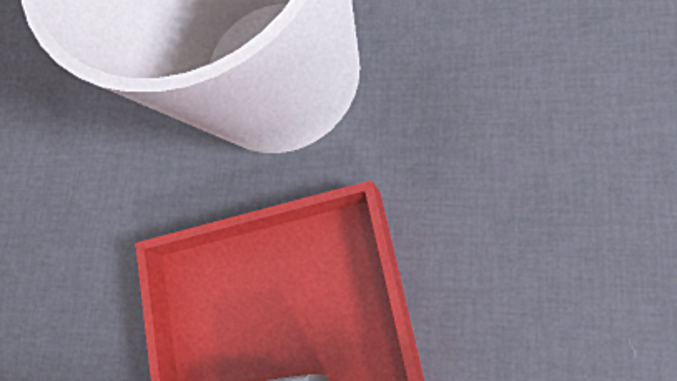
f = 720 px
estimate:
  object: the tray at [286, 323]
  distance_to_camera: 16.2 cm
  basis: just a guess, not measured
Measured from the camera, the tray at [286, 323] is 20.4 cm away.
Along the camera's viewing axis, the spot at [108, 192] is 23.1 cm out.
